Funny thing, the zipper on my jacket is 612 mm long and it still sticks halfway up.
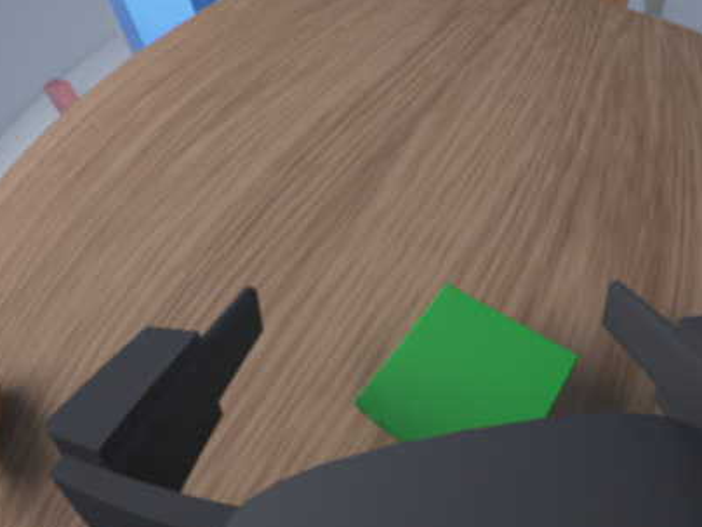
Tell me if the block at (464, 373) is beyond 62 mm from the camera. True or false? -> true
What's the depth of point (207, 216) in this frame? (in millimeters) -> 199 mm
